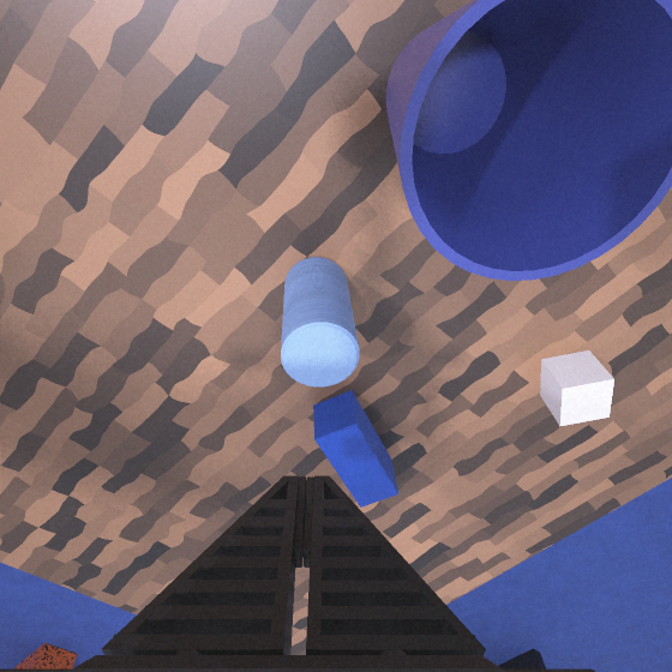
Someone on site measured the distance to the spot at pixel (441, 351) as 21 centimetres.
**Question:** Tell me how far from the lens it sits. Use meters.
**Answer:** 0.21 m.

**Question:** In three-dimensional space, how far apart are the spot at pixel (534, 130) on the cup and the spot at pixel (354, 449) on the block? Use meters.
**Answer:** Straight line: 0.133 m.

